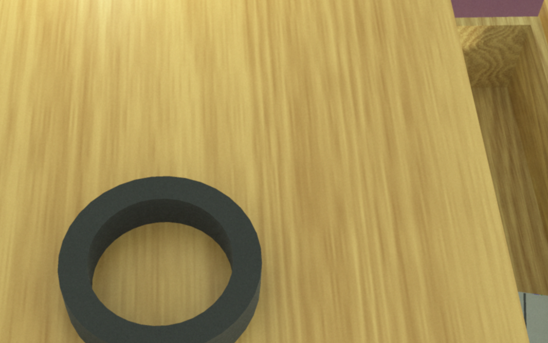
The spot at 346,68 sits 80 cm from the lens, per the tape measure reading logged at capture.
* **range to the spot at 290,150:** 75 cm
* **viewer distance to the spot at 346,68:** 80 cm
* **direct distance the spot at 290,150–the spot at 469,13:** 218 cm
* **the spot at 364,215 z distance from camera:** 72 cm
